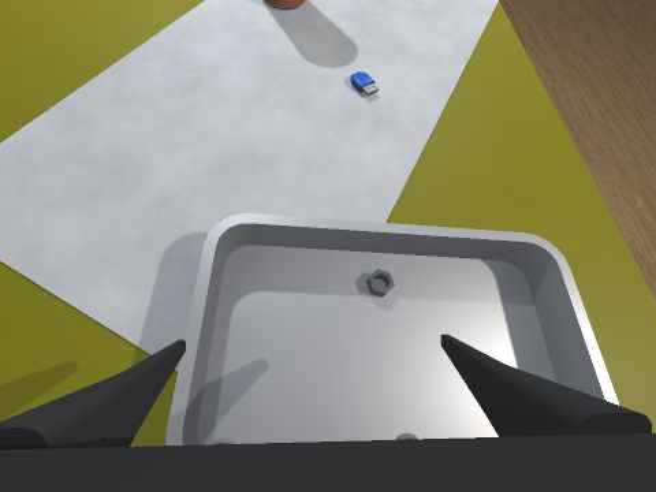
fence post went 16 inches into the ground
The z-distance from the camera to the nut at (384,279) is 9 inches.
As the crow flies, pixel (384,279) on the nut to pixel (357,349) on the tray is 2 inches.
